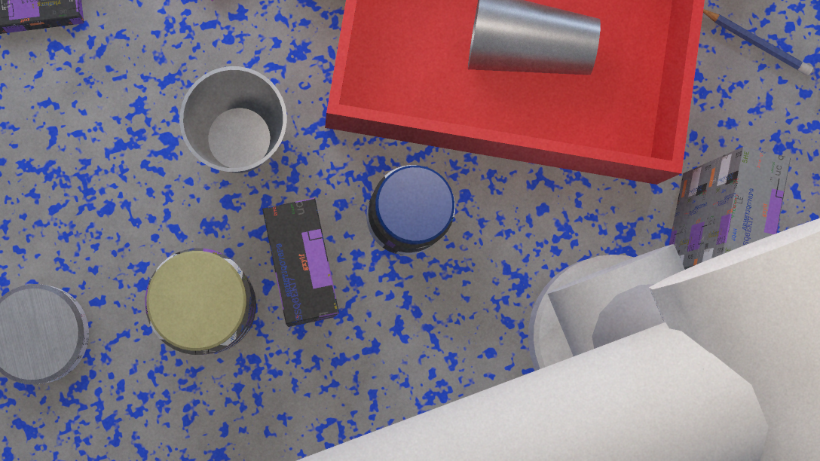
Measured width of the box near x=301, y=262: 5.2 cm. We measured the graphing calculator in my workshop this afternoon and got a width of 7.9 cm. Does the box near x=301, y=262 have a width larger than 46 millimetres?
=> yes
